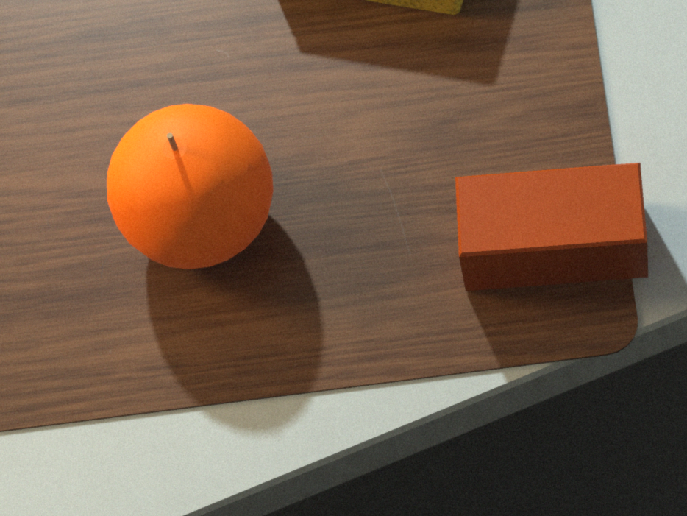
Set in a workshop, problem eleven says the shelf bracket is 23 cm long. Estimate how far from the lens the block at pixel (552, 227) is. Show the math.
Physical size ≈ 7.5 cm
Opposite edges: (458, 234), (644, 219)
Size in the image = √((644 − 458)² + (234 − 219)²) = 187 px
Focal length ≈ 2230 px
Distance = focal length × physical size ÷ size in the image = 2230 × 7.5 ÷ 187 = 89.4 cm
